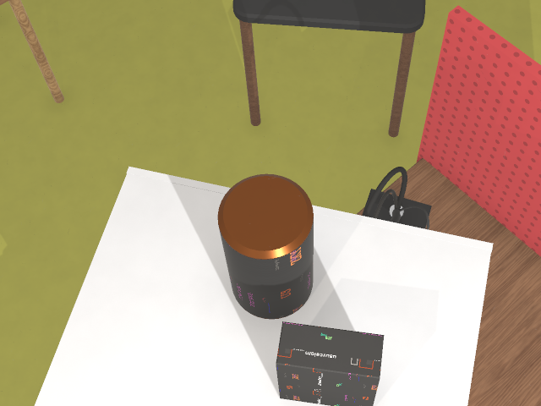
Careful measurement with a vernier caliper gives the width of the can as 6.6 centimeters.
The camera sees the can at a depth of 57.3 centimeters.
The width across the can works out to 6.6 centimeters.
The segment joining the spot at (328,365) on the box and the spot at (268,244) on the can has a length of 9.3 centimeters.
